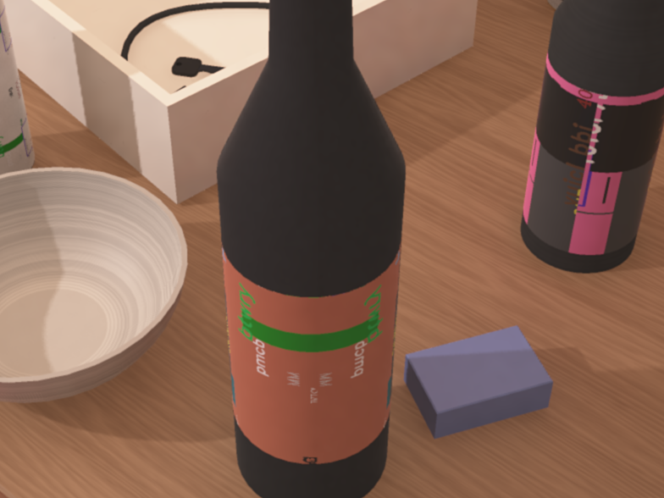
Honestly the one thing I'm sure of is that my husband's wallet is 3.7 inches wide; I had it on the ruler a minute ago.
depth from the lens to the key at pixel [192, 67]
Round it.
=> approx. 33 inches
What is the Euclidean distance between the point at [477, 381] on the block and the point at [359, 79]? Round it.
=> approx. 9 inches
